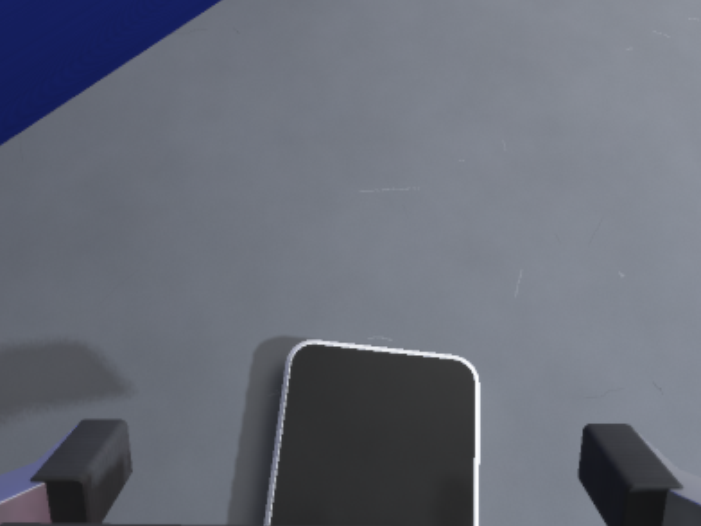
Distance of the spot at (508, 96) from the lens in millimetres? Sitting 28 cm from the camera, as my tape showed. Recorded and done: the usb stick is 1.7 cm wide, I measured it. 280 millimetres
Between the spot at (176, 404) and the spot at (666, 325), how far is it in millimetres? 188 millimetres
